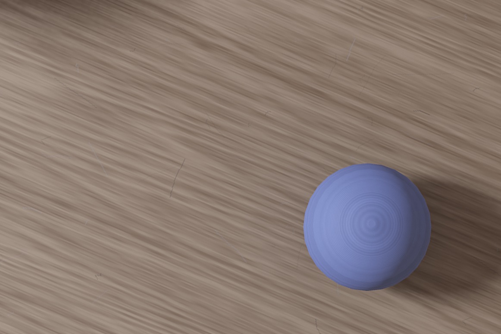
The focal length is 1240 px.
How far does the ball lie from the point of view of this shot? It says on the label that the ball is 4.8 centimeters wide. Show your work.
Physical size = 4.8 cm (given)
Opposite edges: (322, 272), (412, 182)
Apparent size = sqrt((412 - 322)^2 + (272 - 182)^2) = 127 px
Depth = focal length * physical size / apparent size = 1240 * 4.8 / 127 = 46.9 cm
